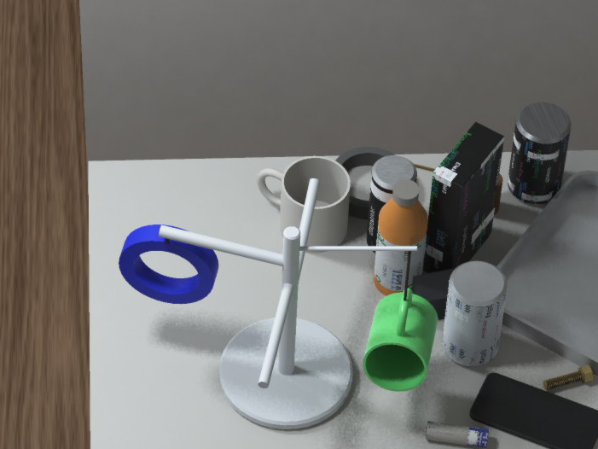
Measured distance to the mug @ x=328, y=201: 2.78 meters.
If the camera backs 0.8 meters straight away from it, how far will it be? That would be 3.58 meters.
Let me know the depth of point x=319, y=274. The camera is separated from point x=319, y=274 by 2.73 meters.
